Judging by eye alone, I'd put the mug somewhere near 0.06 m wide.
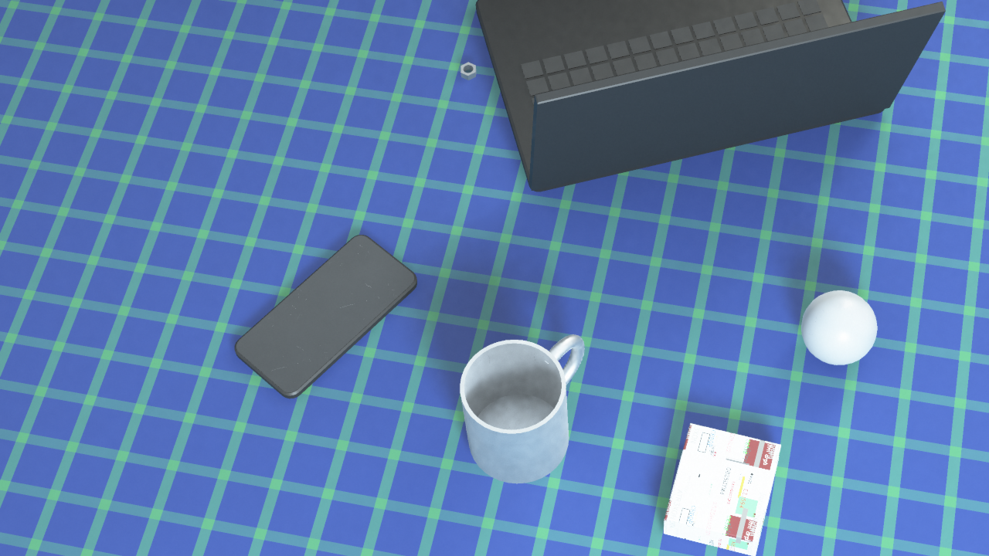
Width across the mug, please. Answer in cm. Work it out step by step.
Distance from the camera ≈ 128.0 cm
Edge pixels: (460, 394), (567, 413)
Span in the image = √((567 - 460)² + (413 - 394)²) = 109 px
Focal length ≈ 1770 px
Real span = distance from the camera · span in the image / focal length = 128.0 · 109 / 1770 = 7.9 cm
